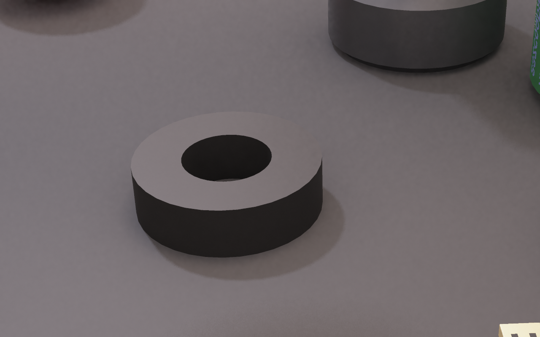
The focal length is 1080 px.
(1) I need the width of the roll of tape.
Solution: About 6.5 cm.
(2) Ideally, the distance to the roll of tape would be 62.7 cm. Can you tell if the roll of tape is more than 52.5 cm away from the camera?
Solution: No.
